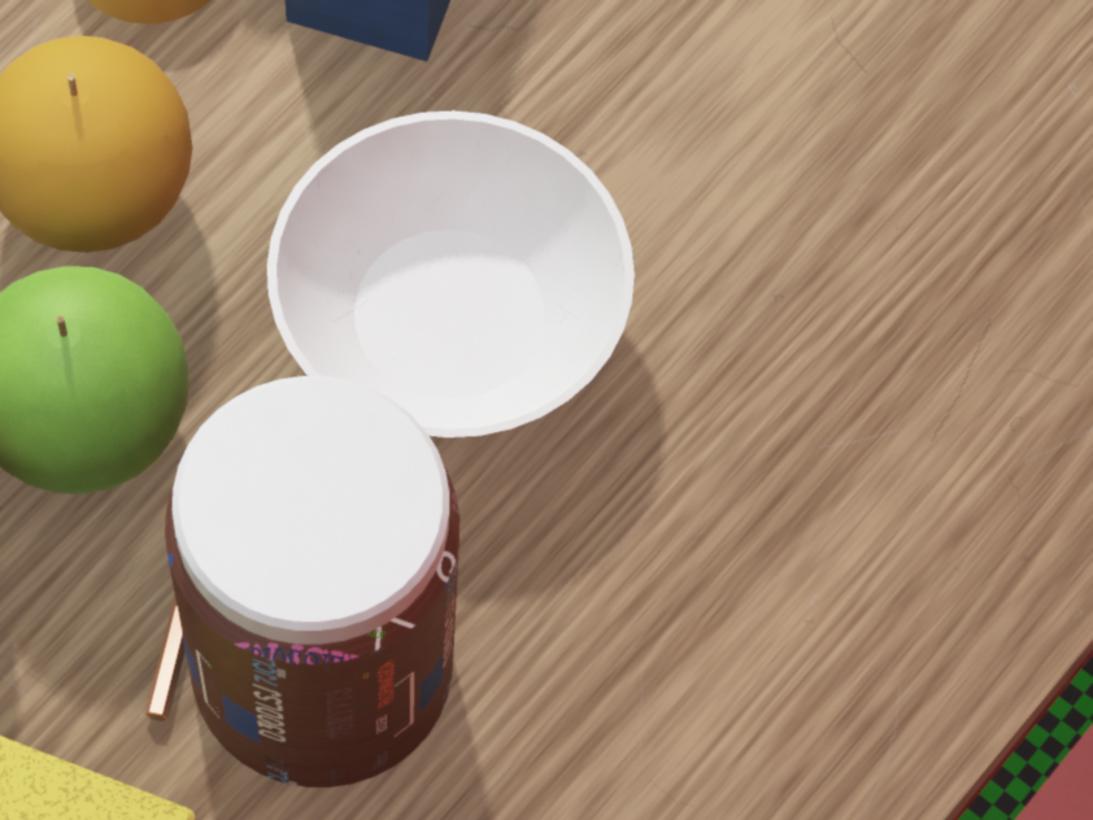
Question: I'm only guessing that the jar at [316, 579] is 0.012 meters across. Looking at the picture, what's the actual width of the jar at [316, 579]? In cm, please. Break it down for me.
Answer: Distance from the camera ≈ 85.5 cm
Endpoints: (173, 581), (456, 581)
Size in pixels = 456 - 173 = 283 px
Focal length ≈ 2960 px
Physical size = distance from the camera × size in pixels / focal length = 85.5 × 283 / 2960 = 8.2 cm
